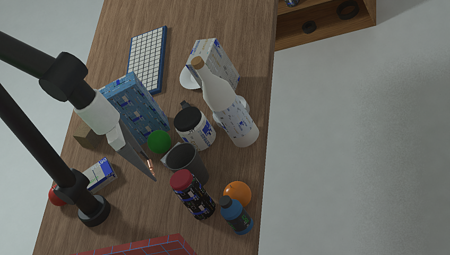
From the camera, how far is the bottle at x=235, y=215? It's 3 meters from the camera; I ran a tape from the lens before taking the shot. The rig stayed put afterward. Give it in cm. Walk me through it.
Depth = 300.0 cm (your figure)
So the depth is 300.0 cm.
